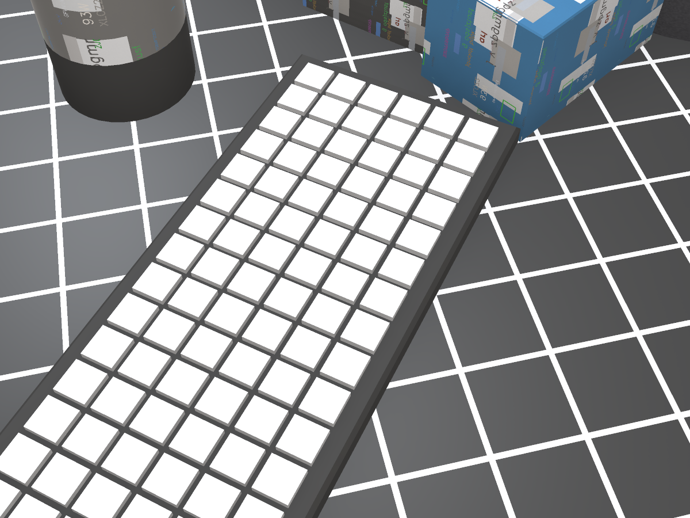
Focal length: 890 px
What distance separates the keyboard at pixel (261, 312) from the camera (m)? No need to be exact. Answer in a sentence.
In camera coordinates, the keyboard at pixel (261, 312) has a depth of 0.39 m.
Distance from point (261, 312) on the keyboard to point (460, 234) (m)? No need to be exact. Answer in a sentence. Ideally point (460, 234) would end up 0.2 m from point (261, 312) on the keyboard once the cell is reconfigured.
The straight-line distance between point (261, 312) on the keyboard and point (460, 234) is 0.1 m.
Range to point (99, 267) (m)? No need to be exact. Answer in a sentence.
The distance between the lens and point (99, 267) is 0.43 m.
